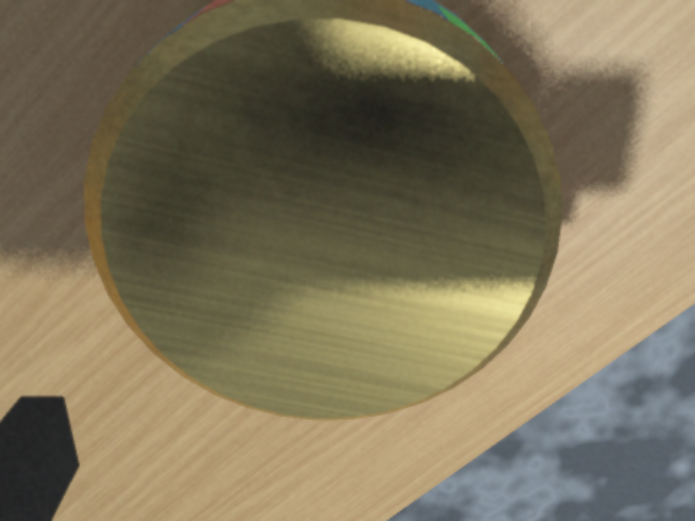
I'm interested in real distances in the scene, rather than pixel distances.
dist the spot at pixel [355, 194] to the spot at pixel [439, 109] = 2 cm.
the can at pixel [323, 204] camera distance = 12 cm.
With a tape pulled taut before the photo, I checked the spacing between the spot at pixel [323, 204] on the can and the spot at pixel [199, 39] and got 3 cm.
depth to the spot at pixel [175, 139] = 10 cm.
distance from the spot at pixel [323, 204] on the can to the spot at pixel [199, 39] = 3 cm.
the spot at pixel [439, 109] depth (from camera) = 10 cm.
